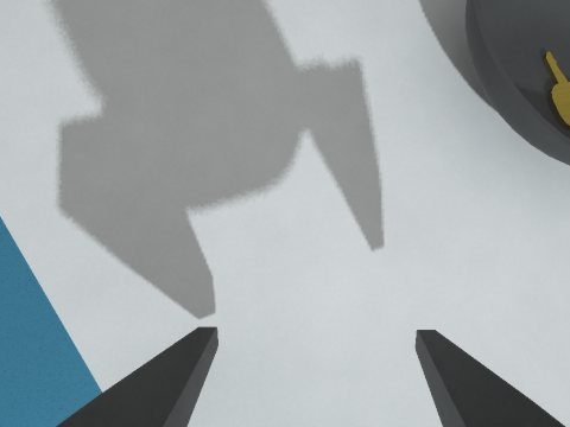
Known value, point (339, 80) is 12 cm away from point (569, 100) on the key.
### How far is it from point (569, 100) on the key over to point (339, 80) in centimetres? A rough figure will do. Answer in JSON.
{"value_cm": 12}

